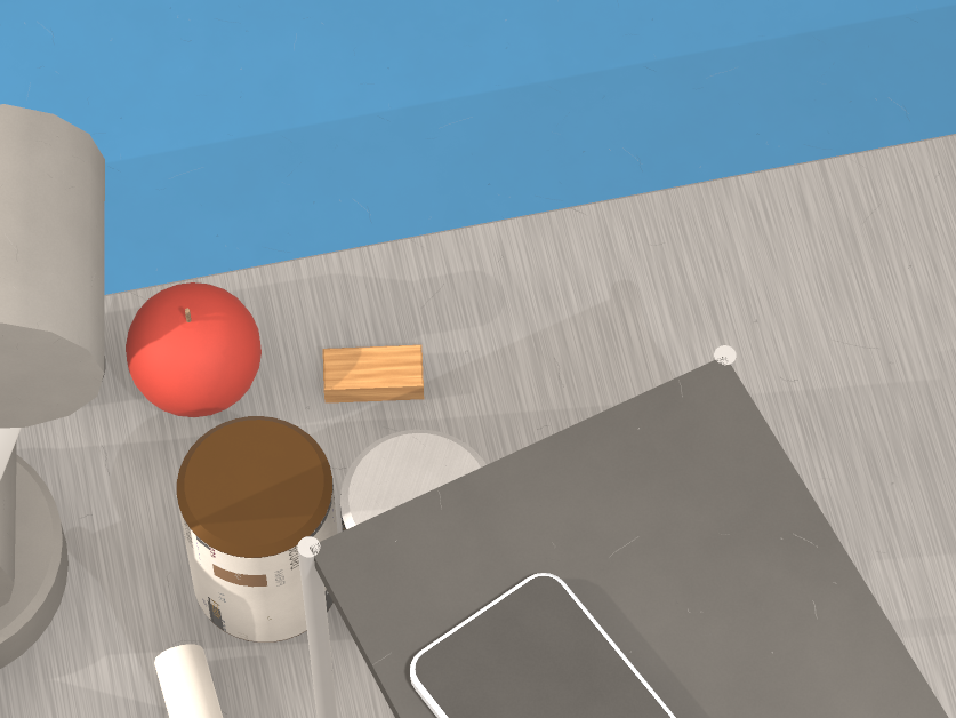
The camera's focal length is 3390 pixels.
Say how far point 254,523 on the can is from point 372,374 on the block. 0.17 metres.
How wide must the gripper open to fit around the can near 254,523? 0.07 metres.
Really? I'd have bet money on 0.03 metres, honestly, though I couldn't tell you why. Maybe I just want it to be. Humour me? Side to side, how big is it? 0.07 metres.
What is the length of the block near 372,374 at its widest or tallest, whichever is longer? 0.05 metres.
